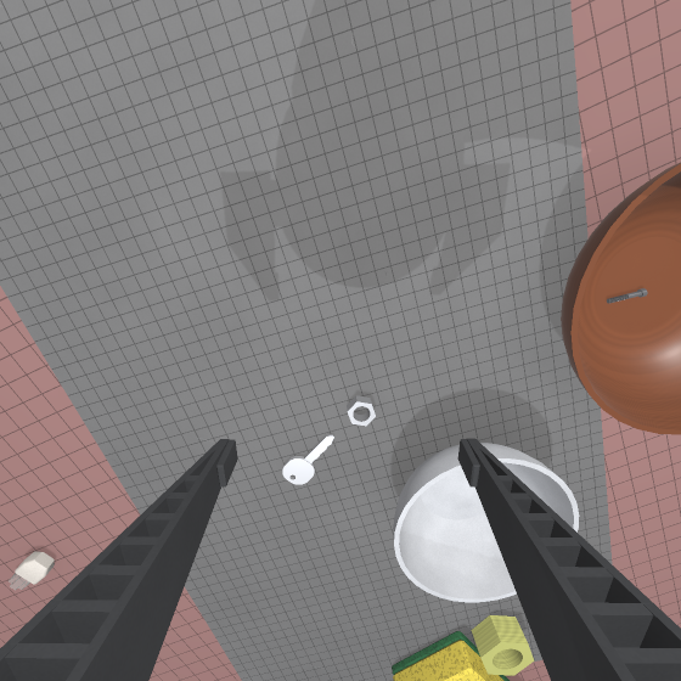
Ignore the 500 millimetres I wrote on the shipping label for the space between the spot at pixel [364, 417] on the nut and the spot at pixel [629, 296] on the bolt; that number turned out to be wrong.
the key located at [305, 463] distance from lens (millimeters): 243
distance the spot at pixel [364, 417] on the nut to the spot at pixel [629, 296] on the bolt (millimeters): 170
